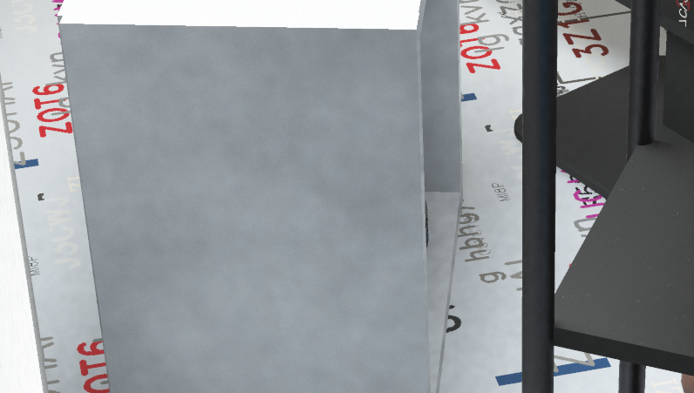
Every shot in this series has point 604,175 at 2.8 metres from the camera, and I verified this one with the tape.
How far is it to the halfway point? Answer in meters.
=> 1.4
